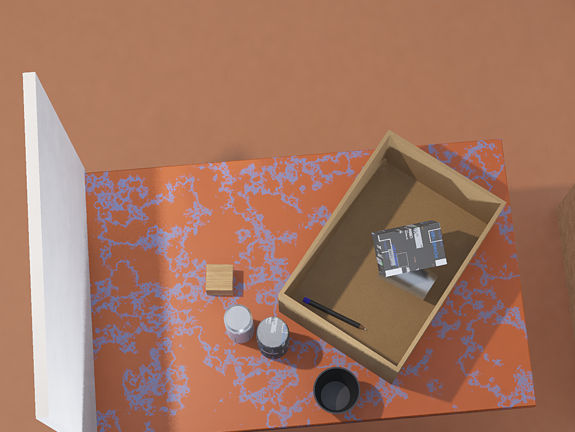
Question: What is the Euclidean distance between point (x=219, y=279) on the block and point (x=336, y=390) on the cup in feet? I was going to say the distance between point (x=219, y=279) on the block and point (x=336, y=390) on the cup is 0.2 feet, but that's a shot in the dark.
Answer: 1

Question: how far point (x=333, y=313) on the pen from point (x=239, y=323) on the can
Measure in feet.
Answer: 0.7

